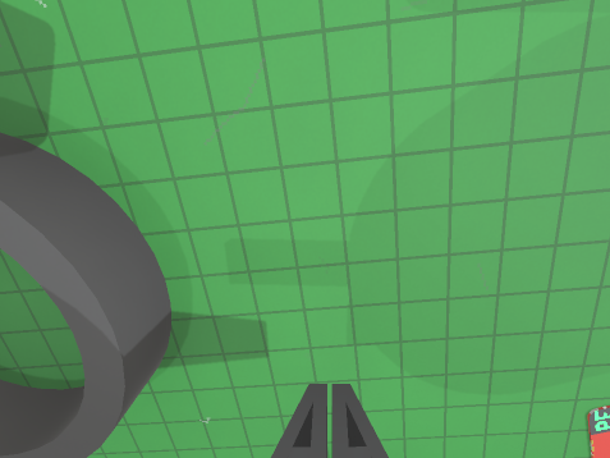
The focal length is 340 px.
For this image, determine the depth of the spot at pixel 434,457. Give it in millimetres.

114 millimetres

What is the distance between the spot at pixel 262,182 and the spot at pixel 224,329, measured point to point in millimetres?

48 millimetres

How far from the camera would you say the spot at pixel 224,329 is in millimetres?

105 millimetres

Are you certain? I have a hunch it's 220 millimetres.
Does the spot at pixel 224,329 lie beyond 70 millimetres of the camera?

Yes

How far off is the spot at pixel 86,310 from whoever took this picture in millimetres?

77 millimetres

